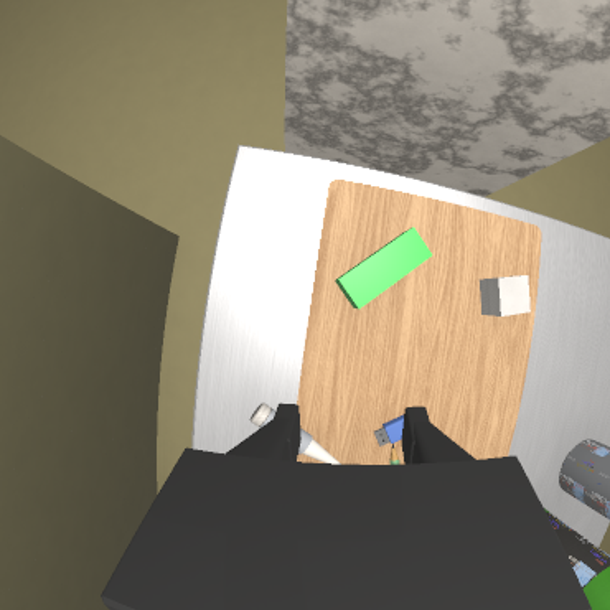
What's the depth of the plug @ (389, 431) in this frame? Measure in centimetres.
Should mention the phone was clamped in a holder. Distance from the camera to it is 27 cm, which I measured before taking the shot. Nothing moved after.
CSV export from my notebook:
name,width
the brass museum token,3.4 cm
27cm

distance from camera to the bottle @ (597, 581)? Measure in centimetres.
15.9cm

